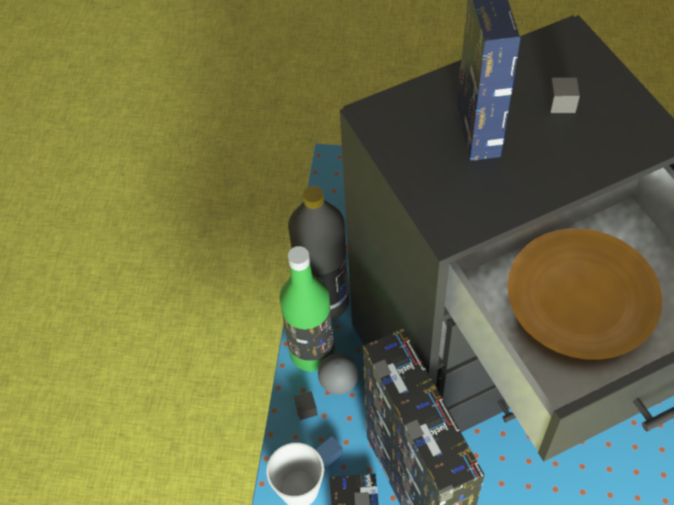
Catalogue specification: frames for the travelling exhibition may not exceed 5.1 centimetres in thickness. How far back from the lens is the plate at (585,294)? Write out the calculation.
Actual size ≈ 18.1 cm
Opposite edges: (508, 293), (660, 293)
Size in the image = 660 - 508 = 152 px
Focal length ≈ 940 px
Distance = focal length * actual size / size in the image = 940 * 18.1 / 152 = 111.9 cm
